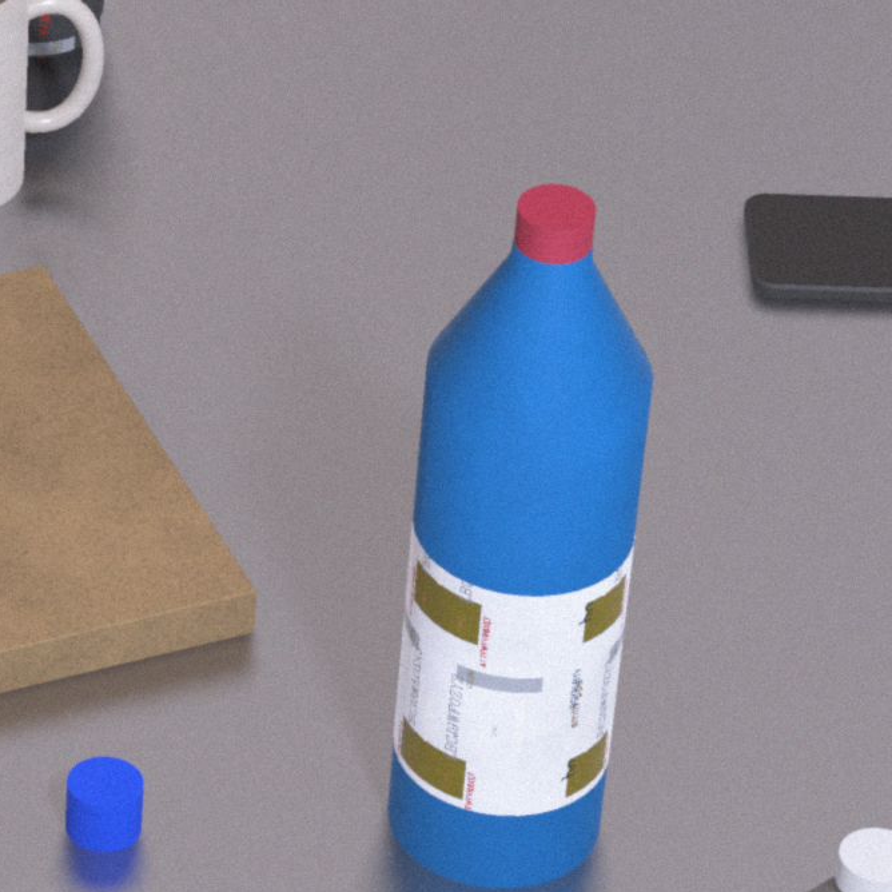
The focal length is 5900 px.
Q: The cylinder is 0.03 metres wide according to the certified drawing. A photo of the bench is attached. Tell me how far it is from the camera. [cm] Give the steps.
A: True size ≈ 3.0 cm (your figure)
Endpoints: (66, 802), (142, 806)
Apparent size = sqrt((142 - 66)^2 + (806 - 802)^2) = 76 px
Distance from the camera = focal length * true size / apparent size = 5900 * 3.0 / 76 = 232.9 cm
